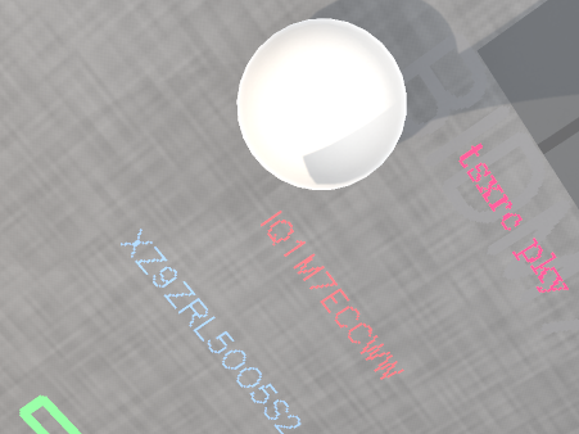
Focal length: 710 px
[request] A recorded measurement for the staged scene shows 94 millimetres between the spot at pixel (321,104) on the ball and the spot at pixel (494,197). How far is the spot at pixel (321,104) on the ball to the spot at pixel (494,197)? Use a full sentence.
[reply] Measured point to point, the spot at pixel (321,104) on the ball and the spot at pixel (494,197) are 94 millimetres apart.
